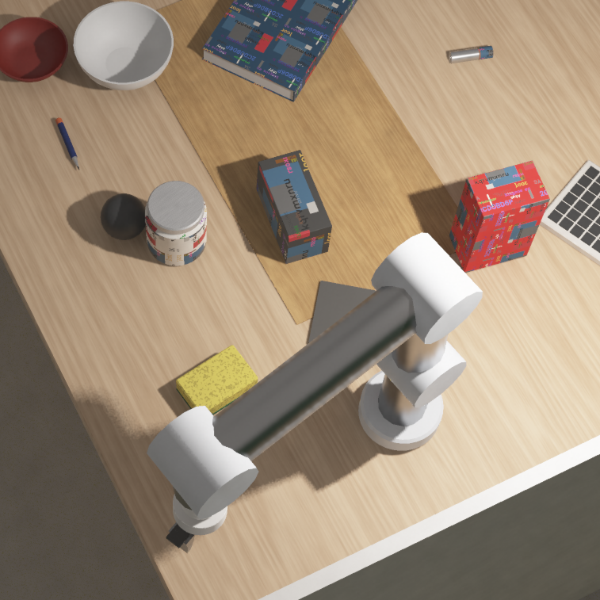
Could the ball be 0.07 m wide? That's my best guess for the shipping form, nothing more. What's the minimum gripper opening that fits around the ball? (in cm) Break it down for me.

Depth ≈ 221.3 cm
Opposite edges: (101, 216), (144, 216)
Size in pixels = 144 − 101 = 43 px
Focal length ≈ 1560 px
Physical size = depth × size in pixels / focal length = 221.3 × 43 / 1560 = 6.1 cm
